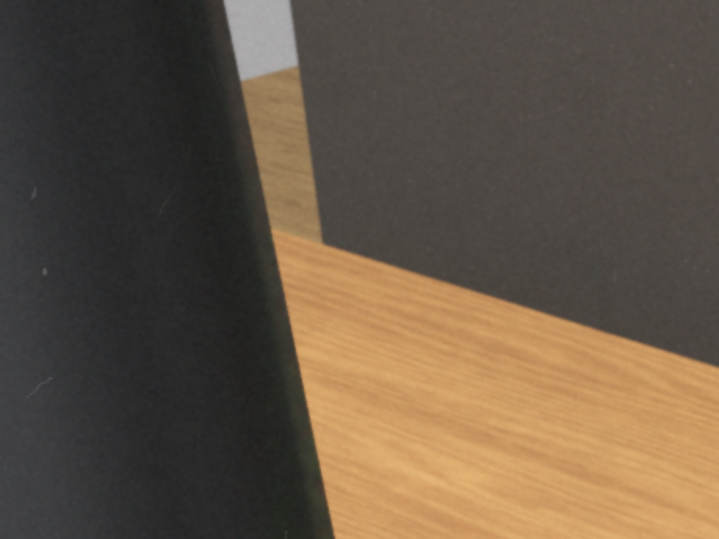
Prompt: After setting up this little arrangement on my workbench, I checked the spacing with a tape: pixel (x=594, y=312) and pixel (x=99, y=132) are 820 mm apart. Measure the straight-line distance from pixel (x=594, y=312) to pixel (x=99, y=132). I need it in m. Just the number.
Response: 0.82

